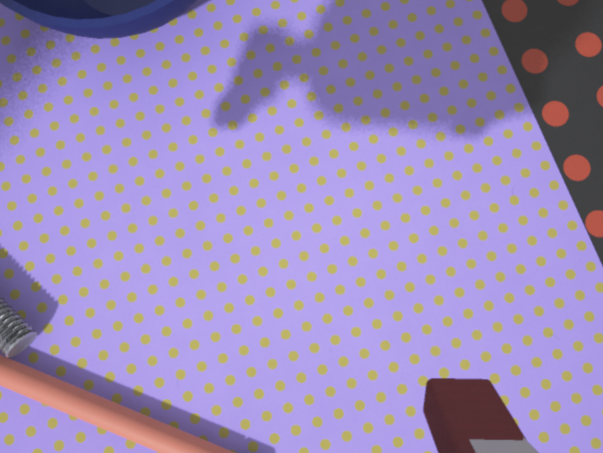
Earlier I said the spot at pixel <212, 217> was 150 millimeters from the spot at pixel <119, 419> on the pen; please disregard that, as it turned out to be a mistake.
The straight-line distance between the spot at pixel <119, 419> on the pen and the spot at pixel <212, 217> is 77 millimeters.
